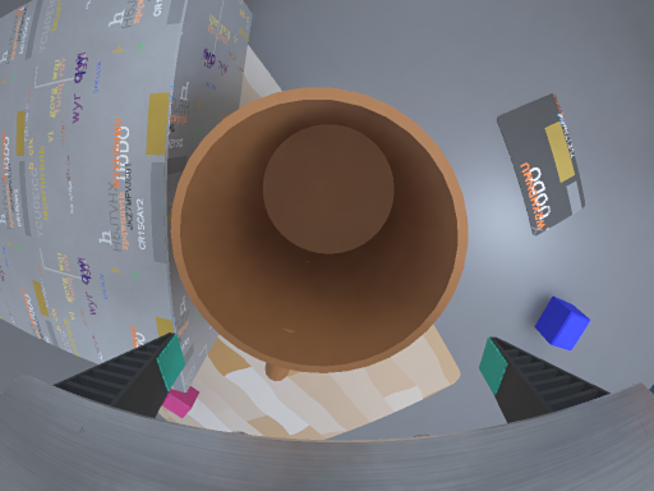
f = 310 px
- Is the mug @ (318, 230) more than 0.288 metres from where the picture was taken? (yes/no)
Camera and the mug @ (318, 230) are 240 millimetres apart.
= no
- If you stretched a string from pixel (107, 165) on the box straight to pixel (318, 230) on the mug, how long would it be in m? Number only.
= 0.155
